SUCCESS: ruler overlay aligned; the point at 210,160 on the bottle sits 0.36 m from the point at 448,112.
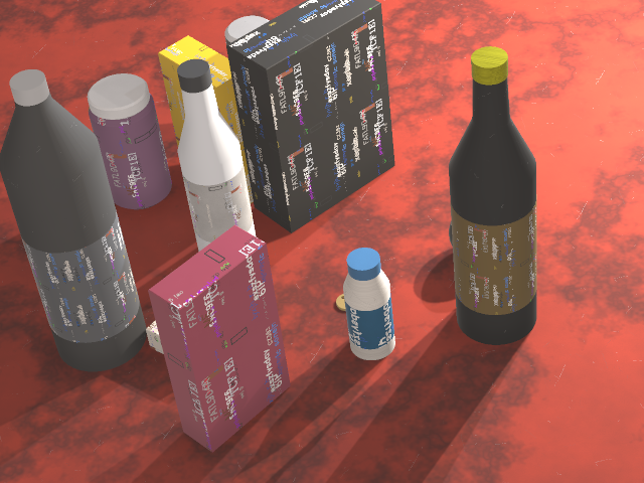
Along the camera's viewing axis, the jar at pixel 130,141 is 1.49 m out.
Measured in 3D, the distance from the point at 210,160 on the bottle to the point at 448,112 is 0.36 m.
